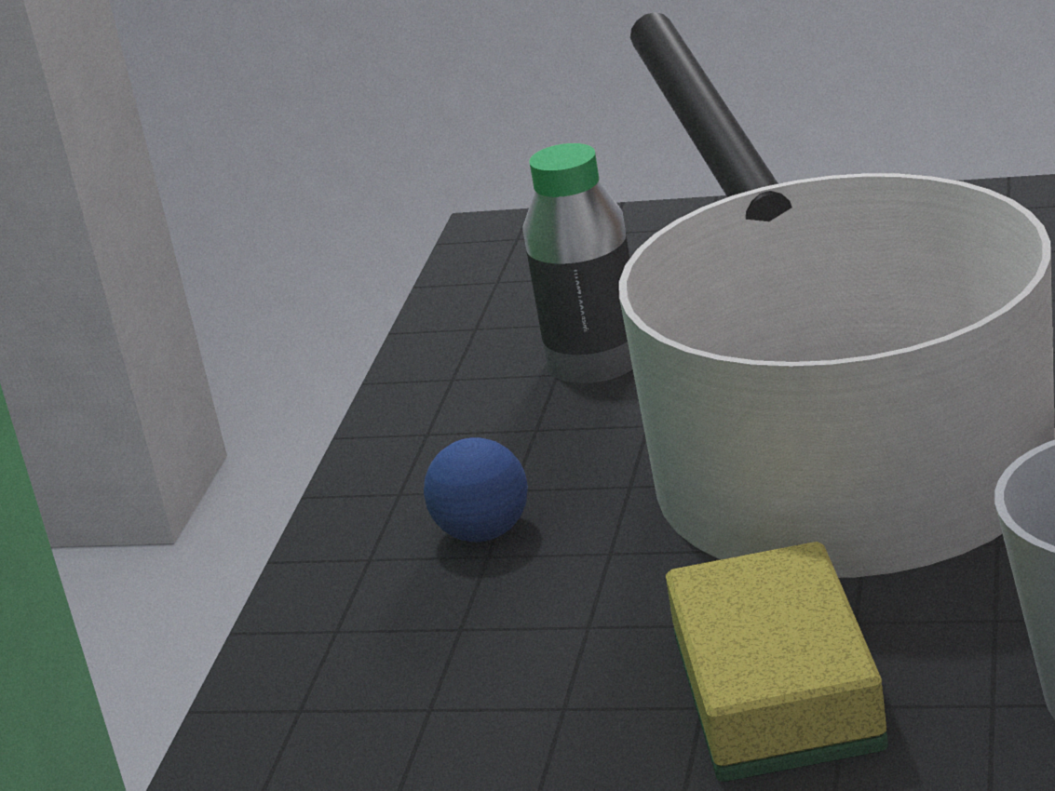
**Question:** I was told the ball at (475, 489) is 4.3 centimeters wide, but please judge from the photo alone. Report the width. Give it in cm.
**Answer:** Approximately 4.2 centimeters.

